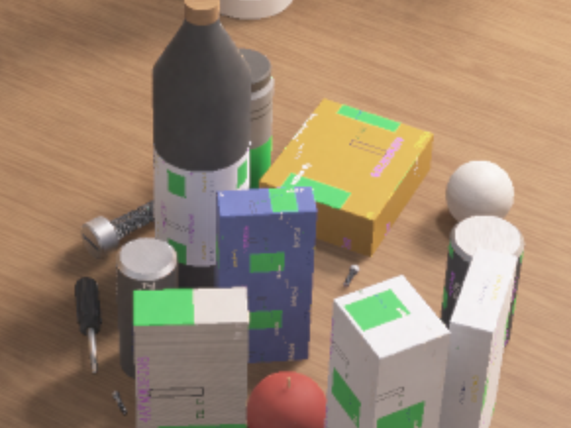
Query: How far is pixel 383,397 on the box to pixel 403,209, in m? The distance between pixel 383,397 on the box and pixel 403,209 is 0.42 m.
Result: 0.42 m
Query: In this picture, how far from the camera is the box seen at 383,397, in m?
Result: about 1.43 m
